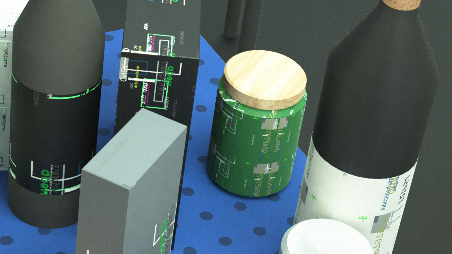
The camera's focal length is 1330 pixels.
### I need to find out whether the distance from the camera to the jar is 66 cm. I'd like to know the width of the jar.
The jar measures 8.1 cm across.

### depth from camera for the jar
Measured from the camera, the jar is 119.2 cm away.

